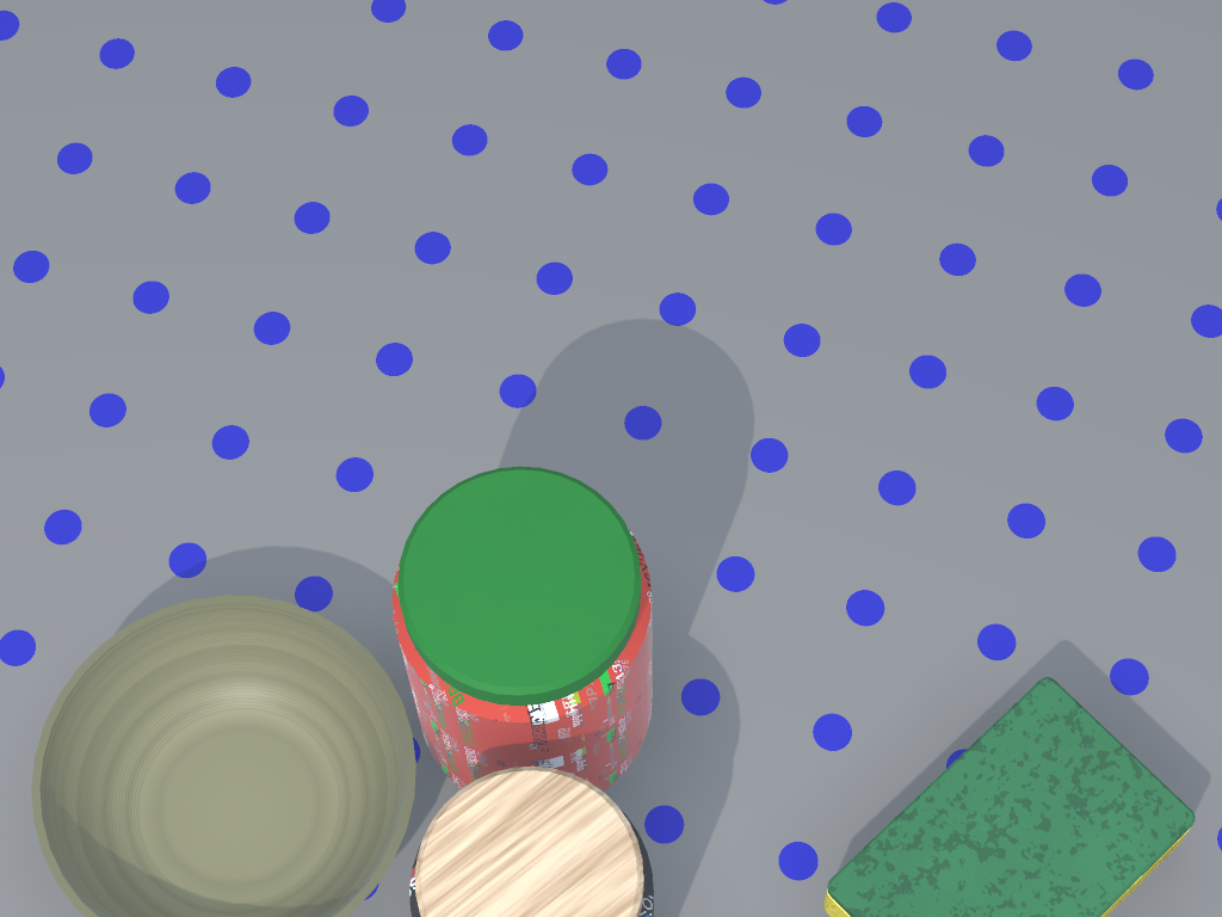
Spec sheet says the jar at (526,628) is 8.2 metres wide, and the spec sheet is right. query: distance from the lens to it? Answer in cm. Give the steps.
8.2 metres can't be right, so I'll go by the picture.
Actual span ≈ 8.3 cm
Opposite edges: (395, 628), (650, 628)
Span in the image = 650 - 395 = 255 px
Focal length ≈ 2830 px
Distance = focal length × actual span / span in the image = 2830 × 8.3 / 255 = 92.1 cm
